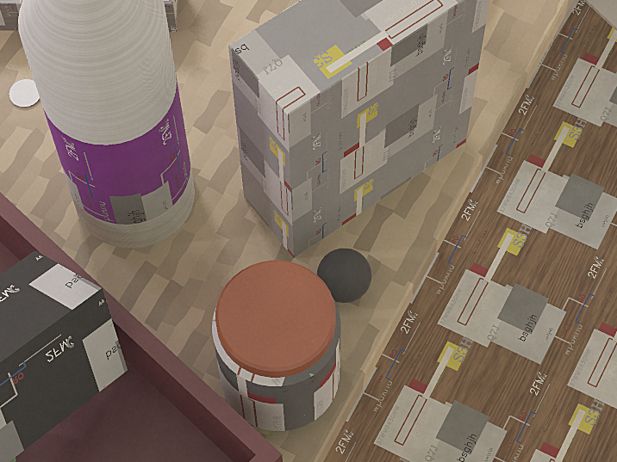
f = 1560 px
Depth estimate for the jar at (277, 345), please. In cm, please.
around 96.8 cm

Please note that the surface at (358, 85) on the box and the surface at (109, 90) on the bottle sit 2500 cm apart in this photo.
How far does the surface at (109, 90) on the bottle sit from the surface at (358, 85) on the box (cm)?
I think there's been a mix-up: it looks like 15.4 cm, not 2500 cm.

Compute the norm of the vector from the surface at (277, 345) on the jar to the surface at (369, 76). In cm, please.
around 17.6 cm

